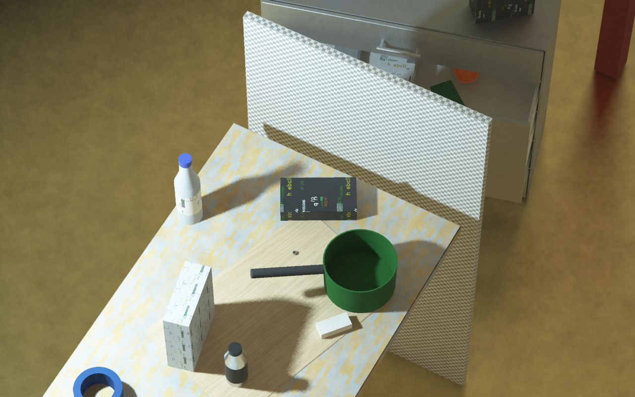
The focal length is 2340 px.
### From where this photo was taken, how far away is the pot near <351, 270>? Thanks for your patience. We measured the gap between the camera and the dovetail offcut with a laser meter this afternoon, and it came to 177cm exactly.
541cm.

